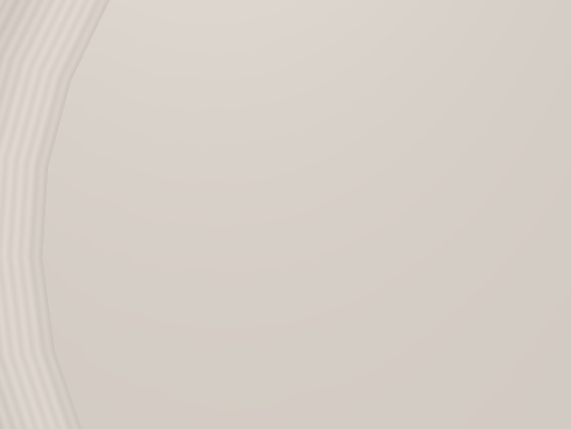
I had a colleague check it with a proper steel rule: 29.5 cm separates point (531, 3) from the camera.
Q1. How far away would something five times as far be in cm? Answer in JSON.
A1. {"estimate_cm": 147.5}

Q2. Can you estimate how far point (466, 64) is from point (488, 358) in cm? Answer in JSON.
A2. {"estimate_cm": 3.6}

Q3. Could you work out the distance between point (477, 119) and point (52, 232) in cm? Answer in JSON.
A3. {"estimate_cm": 4.8}

